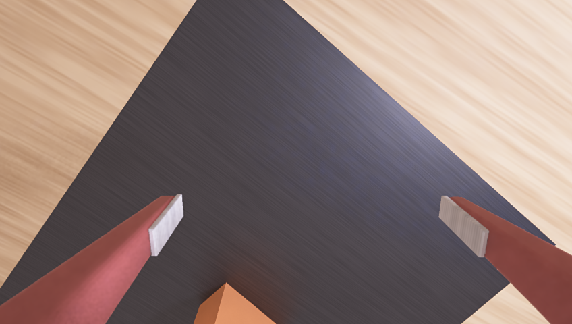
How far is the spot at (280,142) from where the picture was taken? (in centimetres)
Somewhere near 28.7 centimeters.
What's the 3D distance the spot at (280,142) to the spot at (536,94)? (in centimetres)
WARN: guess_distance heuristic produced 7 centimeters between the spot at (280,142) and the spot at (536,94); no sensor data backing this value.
They're about 20.3 centimeters apart.
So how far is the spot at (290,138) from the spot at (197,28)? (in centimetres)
It comes to 10.8 centimeters.
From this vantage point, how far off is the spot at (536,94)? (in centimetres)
I'd estimate 27.4 centimeters.
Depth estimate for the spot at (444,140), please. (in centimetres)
I'd estimate 28.5 centimeters.
